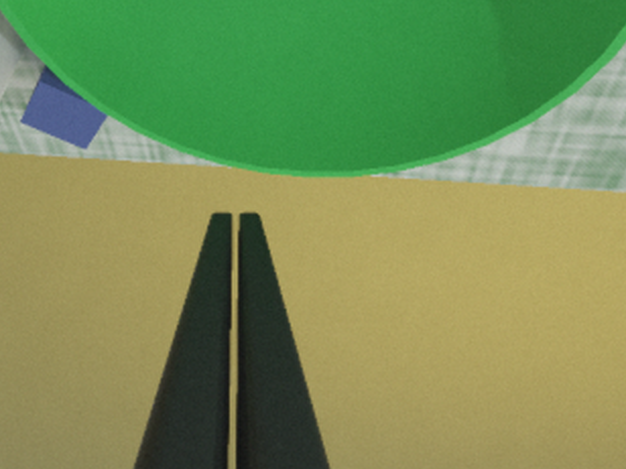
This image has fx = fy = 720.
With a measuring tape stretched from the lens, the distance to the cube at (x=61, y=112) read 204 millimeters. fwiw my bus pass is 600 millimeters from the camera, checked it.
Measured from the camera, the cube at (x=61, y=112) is 204 millimeters away.
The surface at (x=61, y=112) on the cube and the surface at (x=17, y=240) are 1608 millimeters apart.
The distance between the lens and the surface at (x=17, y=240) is 1681 millimeters.
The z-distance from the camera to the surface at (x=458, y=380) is 2140 millimeters.
